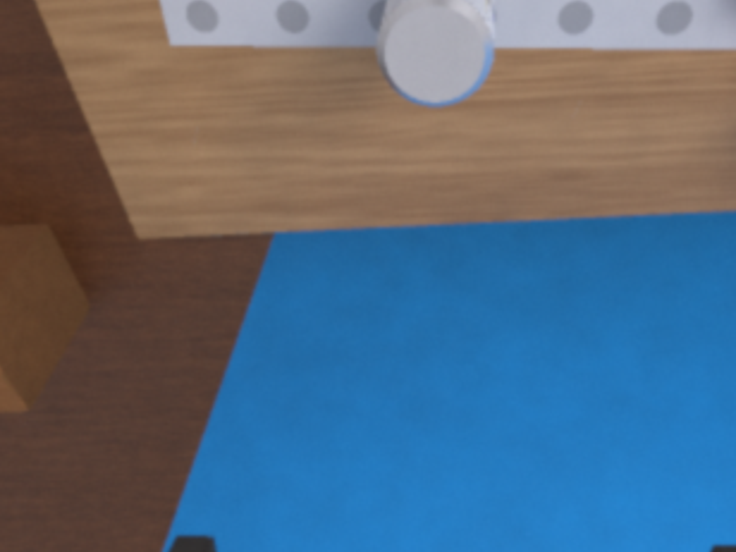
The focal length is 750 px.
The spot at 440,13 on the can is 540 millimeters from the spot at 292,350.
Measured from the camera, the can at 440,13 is 325 millimeters away.
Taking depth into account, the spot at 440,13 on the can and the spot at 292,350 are 540 millimeters apart.
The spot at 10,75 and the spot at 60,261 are 375 millimeters apart.
